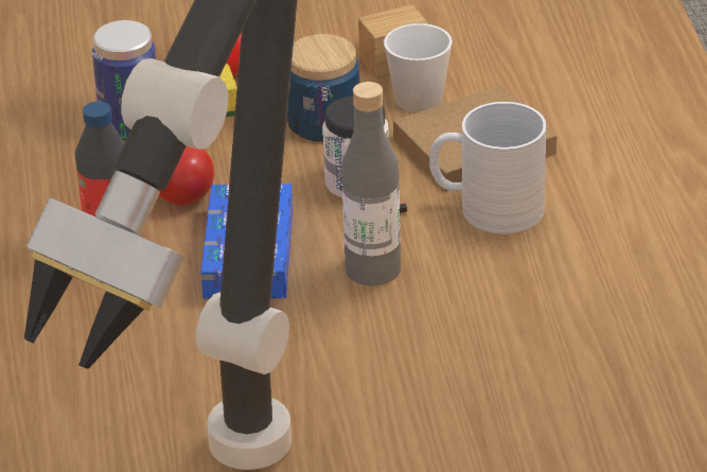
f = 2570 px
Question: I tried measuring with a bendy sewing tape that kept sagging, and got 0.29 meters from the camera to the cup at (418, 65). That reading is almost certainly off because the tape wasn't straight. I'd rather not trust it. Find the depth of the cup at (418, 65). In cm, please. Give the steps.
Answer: True span ~ 10.1 cm
Edge pixels: (414, 24), (430, 107)
Span in pixels = sqrt((430 - 414)**2 + (107 - 24)**2) = 85 px
Distance from the camera = focal length * true span / span in pixels = 2570 * 10.1 / 85 = 305.4 cm
